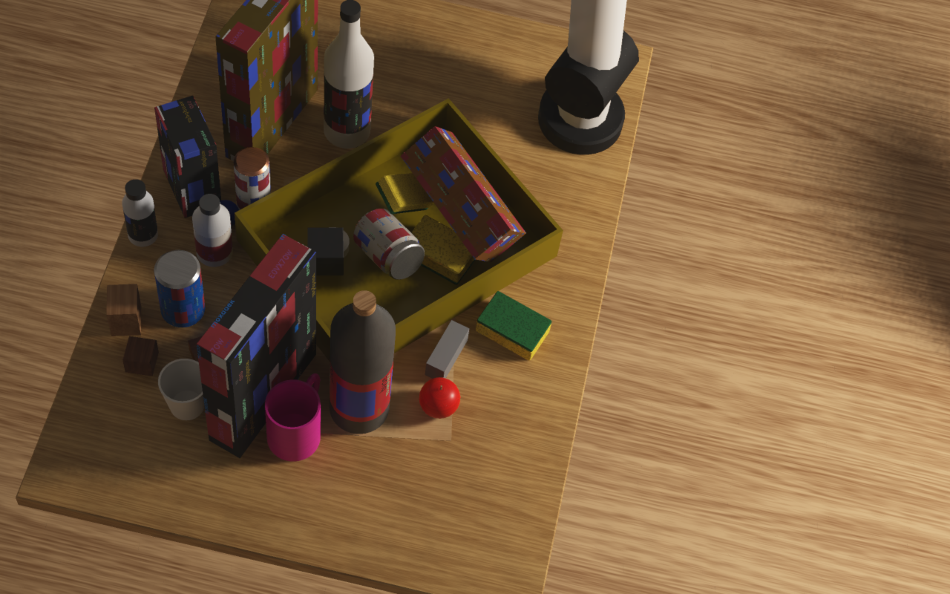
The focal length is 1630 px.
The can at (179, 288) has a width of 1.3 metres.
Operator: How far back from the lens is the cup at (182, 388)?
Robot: About 2.37 metres.
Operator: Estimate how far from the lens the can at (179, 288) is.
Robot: About 2.33 metres.
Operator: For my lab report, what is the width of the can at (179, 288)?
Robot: That 1.3 metres doesn't fit this picture. I'd estimate 0.06 metres.
